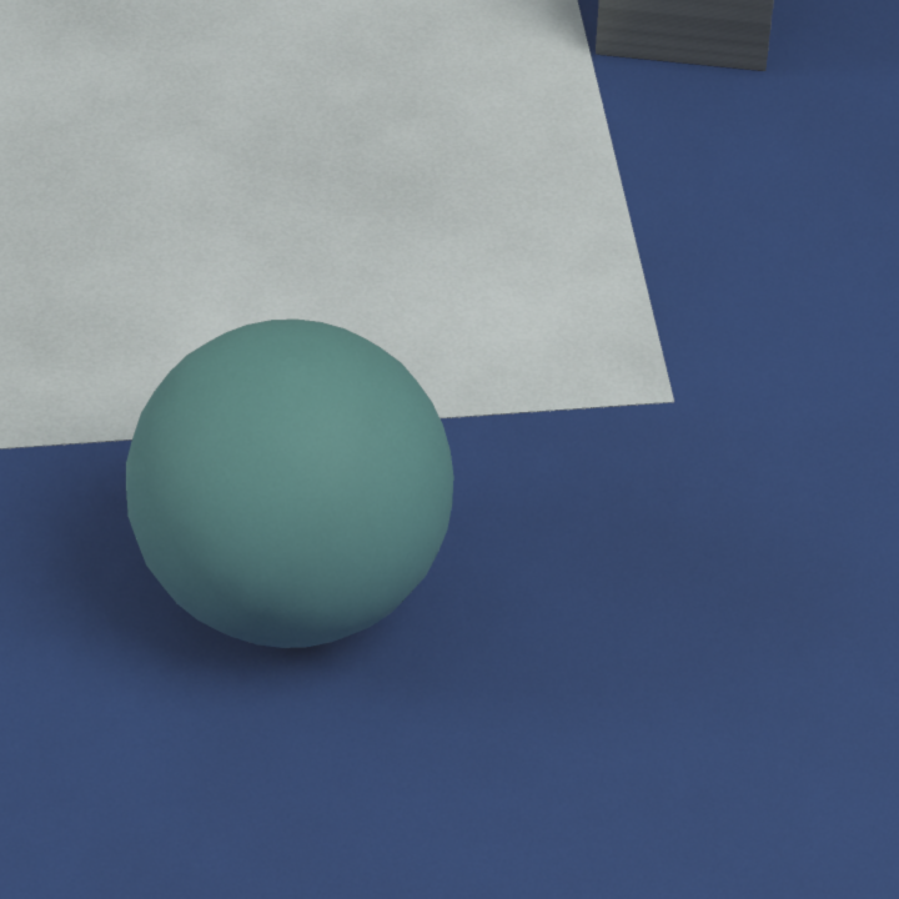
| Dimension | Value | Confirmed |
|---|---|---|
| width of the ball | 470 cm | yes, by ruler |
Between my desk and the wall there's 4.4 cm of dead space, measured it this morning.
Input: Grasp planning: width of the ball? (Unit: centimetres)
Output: Roughly 5.6 cm. The 470 cm figure must have the wrong number or unit.
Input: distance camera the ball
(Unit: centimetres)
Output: About 93.6 cm
